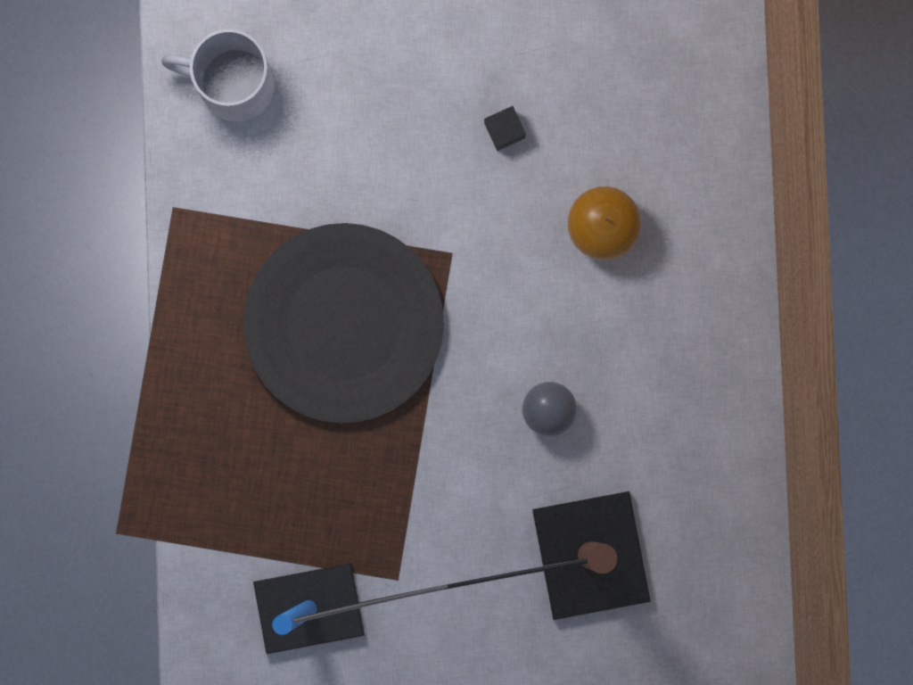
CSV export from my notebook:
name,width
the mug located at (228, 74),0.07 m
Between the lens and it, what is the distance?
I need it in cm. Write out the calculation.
Physical size ≈ 7.0 cm (given)
Opposite edges: (199, 43), (266, 106)
Size in the image = √((266 - 199)² + (106 - 43)²) = 92 px
Focal length ≈ 2540 px
Distance = focal length × physical size / size in the image = 2540 × 7.0 / 92 = 193.3 cm
